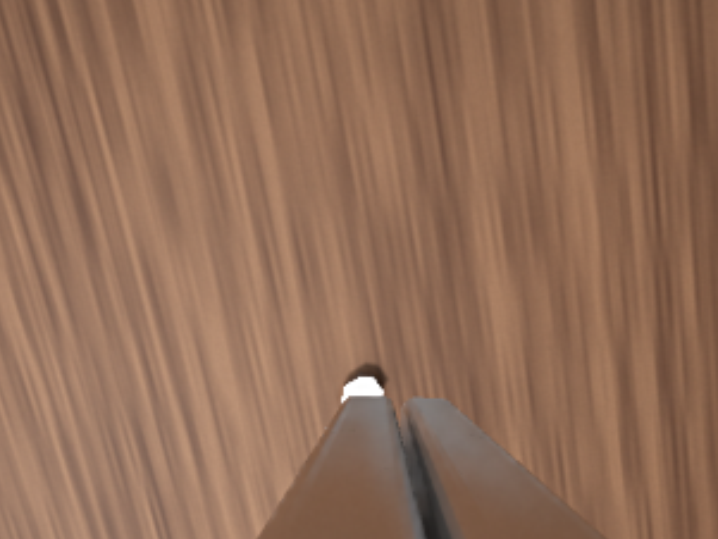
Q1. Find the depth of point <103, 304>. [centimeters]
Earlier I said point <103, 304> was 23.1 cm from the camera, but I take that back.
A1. 19.6 centimeters

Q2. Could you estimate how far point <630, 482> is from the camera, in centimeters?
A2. 20.6 centimeters

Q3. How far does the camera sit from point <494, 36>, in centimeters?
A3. 17.9 centimeters

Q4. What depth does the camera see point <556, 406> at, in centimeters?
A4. 20.1 centimeters

